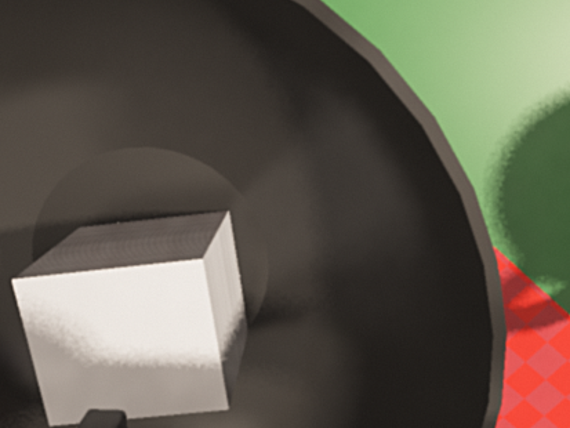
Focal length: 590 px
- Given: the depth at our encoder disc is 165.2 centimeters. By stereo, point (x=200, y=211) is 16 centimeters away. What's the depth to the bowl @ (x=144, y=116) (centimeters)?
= 15.2
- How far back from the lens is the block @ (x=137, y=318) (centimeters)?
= 12.9
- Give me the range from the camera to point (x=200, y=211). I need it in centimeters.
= 16
